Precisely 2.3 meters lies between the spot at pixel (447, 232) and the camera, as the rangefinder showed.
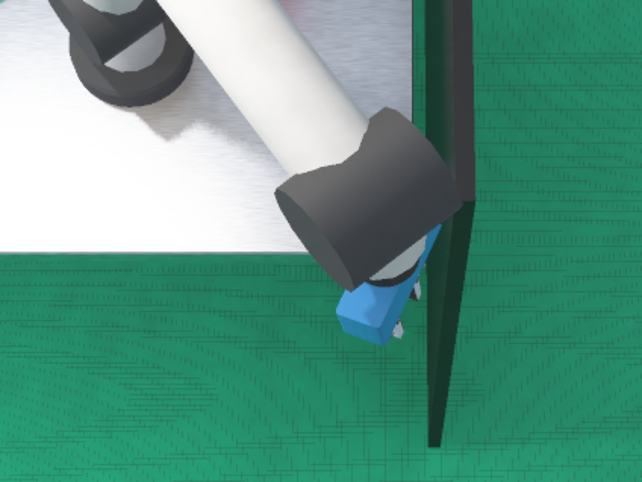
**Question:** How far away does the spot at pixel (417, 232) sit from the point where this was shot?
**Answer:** Roughly 1.69 meters.

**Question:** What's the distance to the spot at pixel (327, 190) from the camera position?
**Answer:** Roughly 1.65 meters.

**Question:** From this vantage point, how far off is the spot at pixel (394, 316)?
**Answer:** Roughly 1.84 meters.

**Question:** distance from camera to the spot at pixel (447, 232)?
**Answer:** 2.3 meters.

